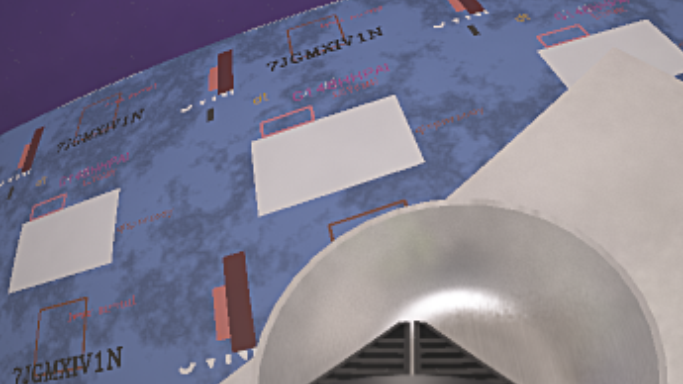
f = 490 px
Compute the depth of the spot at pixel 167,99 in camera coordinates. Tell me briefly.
354 mm, roughly.
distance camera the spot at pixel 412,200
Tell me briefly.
I'd say 244 mm.
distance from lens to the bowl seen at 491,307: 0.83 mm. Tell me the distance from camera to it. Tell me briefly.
0.83 mm can't be right. It looks like about 194 mm.
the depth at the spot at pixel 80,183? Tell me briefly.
Its depth is about 323 mm.
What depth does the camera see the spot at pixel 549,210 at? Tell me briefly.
219 mm or so.
